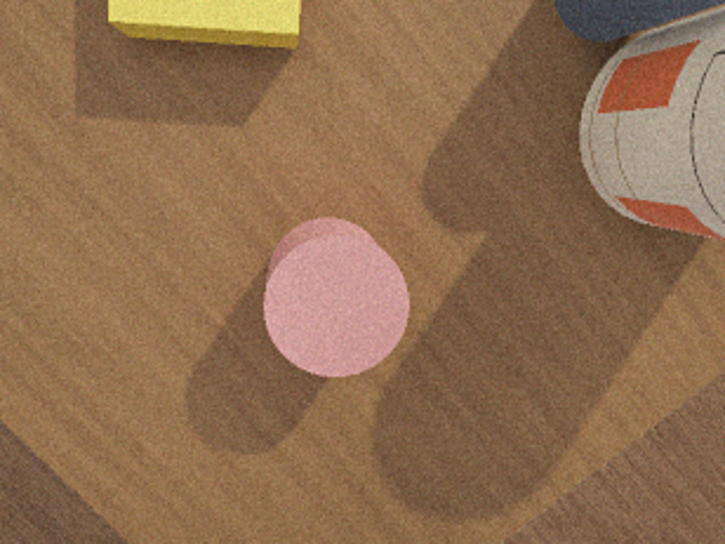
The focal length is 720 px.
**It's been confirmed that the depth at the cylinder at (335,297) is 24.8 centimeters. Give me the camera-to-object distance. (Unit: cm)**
The camera is 24.8 centimeters from the cylinder at (335,297).

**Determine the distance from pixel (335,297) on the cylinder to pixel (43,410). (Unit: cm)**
It comes to 15.1 centimeters.

